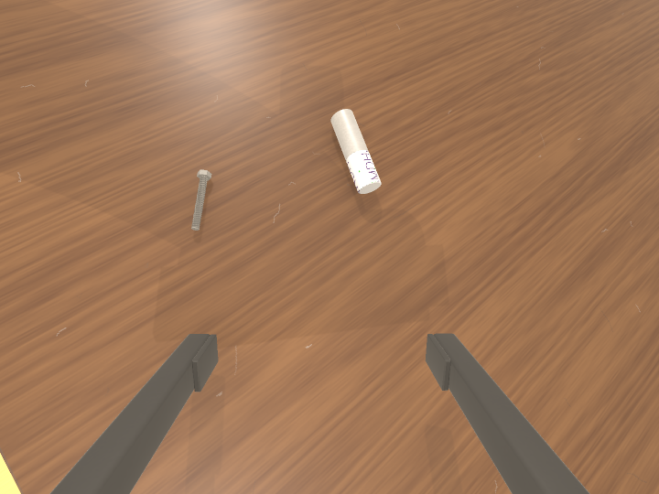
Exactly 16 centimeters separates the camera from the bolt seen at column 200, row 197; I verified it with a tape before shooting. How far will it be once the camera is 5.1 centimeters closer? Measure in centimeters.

10.9 centimeters

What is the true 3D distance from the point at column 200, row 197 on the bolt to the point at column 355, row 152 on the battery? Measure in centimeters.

8.6 centimeters

